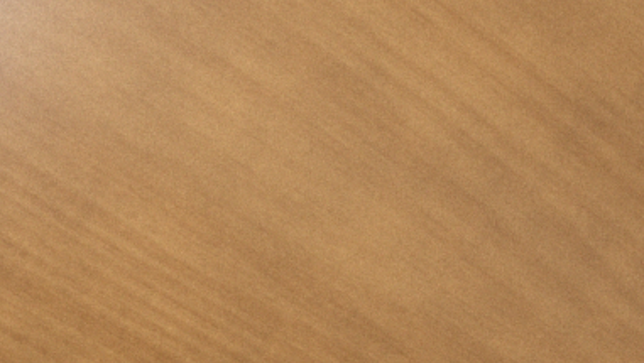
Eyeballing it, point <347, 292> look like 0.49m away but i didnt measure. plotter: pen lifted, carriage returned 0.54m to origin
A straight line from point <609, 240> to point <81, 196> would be 0.25m long.
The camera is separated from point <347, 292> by 0.41m.
